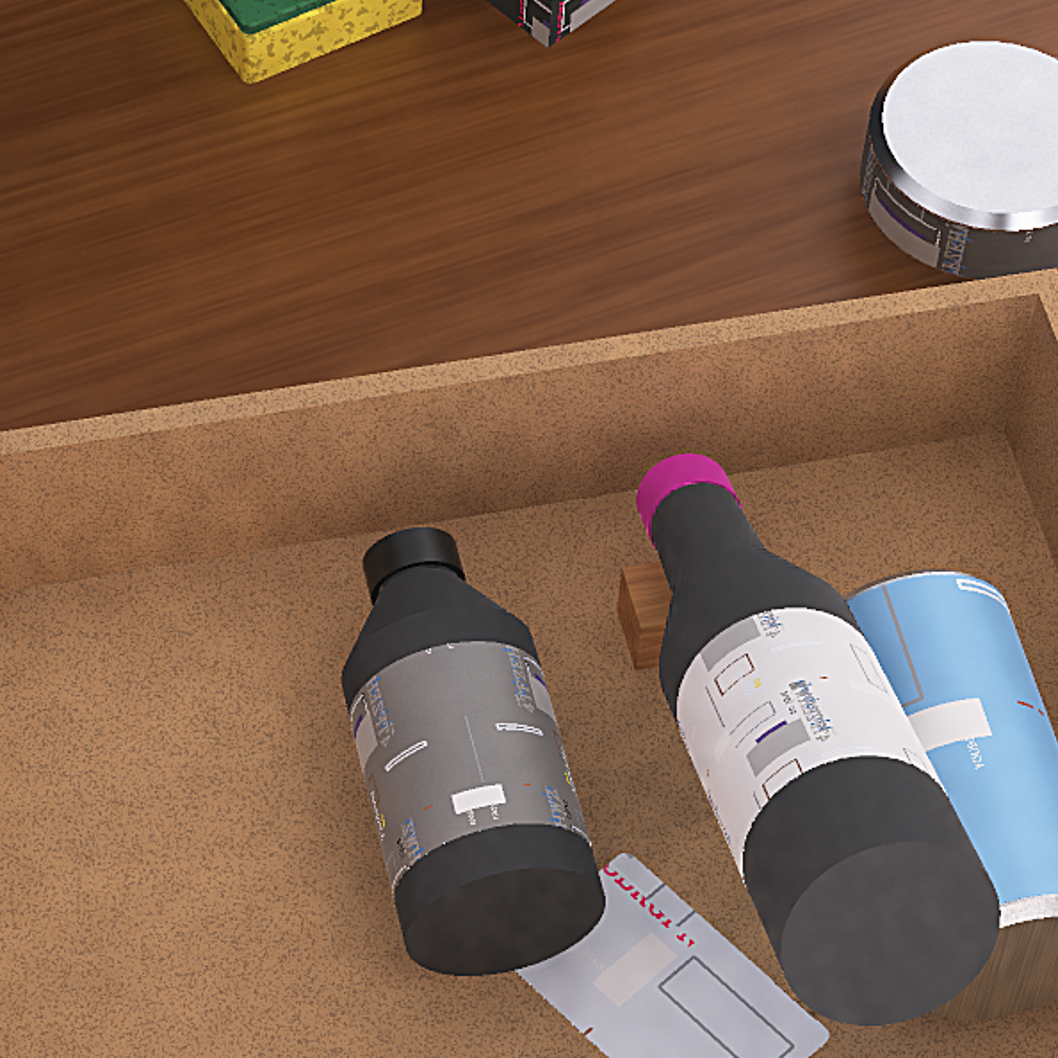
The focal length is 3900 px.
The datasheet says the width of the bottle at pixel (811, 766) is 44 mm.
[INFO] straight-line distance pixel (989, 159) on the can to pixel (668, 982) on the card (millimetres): 239
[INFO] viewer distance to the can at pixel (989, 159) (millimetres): 978
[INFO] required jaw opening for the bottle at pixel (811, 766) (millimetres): 44
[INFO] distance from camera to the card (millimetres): 865
